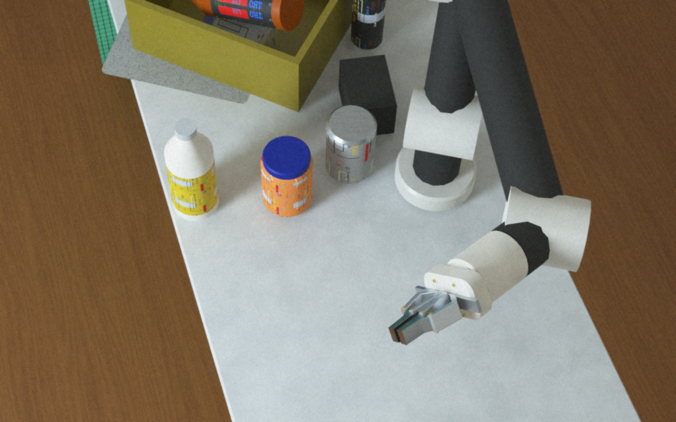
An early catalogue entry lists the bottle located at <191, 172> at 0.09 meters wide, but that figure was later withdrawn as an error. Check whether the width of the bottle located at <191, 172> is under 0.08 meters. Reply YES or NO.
YES.
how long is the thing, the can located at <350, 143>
0.12 meters.
